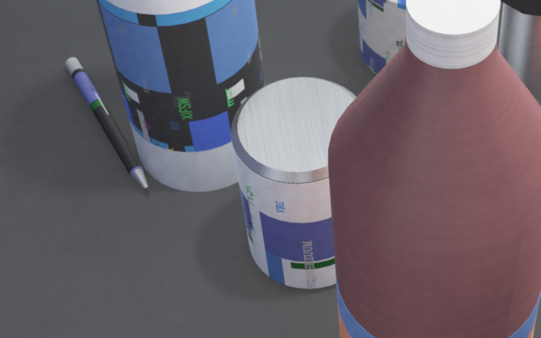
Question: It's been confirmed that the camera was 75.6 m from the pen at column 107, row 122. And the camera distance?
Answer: About 75.6 cm, going by the photo. Is 75.6 m a typo?

